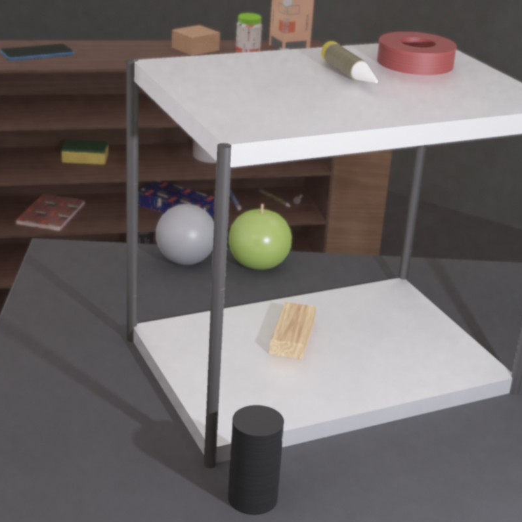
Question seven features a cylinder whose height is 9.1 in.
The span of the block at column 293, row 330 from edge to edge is 1.3 in.
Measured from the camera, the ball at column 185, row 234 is 43.8 in away.
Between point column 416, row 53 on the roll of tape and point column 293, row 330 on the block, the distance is 11 in.
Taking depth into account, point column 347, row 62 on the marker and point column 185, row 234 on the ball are 12.6 in apart.
